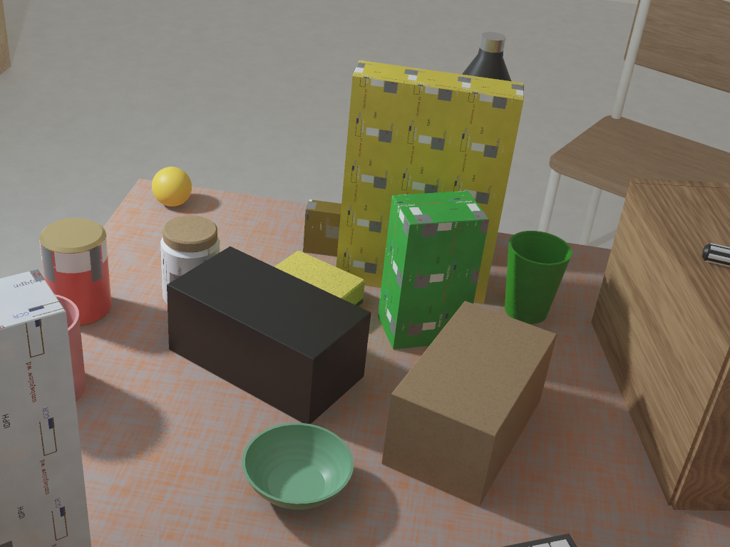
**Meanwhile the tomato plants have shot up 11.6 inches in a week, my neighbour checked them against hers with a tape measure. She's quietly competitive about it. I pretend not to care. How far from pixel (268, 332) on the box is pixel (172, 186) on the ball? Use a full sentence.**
The Euclidean distance from pixel (172, 186) on the ball to pixel (268, 332) on the box measures 16.6 inches.

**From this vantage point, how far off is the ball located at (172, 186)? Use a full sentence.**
Seen from the camera, the ball located at (172, 186) lies at a depth of 52.5 inches.

